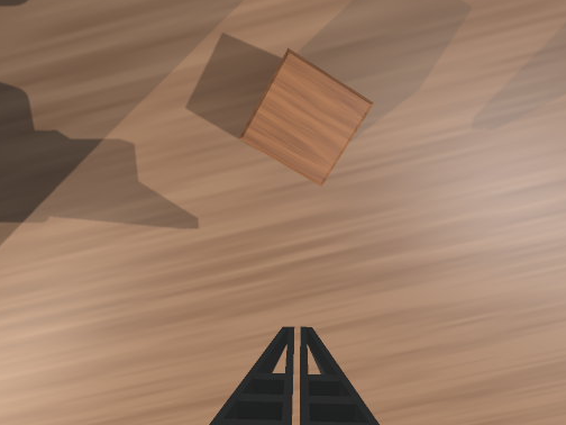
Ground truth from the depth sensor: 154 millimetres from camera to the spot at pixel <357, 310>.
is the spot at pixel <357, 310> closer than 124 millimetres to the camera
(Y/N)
N
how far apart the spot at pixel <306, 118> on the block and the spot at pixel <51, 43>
100 millimetres
